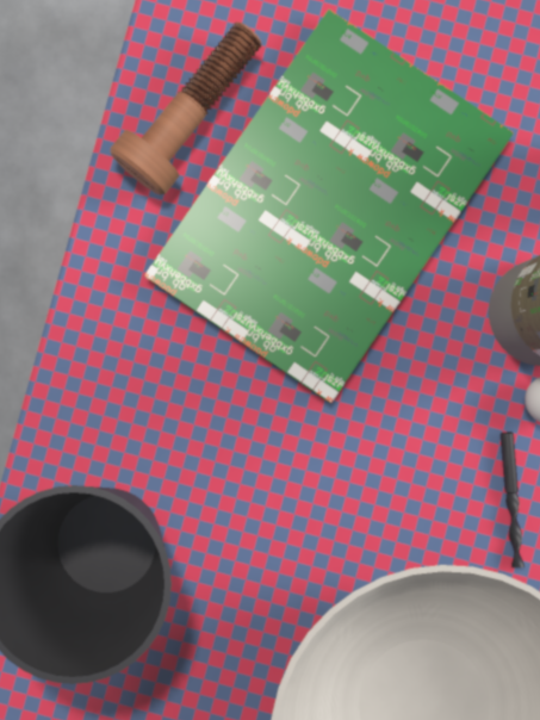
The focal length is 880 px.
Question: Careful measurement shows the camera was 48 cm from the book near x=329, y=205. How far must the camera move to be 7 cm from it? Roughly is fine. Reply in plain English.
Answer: That comes to 41 cm.

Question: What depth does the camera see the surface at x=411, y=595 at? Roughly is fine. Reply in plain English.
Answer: Along the camera's viewing axis, the surface at x=411, y=595 is 47 cm out.

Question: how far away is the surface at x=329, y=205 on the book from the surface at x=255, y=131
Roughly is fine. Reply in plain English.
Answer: The surface at x=329, y=205 on the book and the surface at x=255, y=131 are 6 cm apart.

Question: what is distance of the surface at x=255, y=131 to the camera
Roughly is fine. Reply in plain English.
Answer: The surface at x=255, y=131 sits 48 cm from the camera.

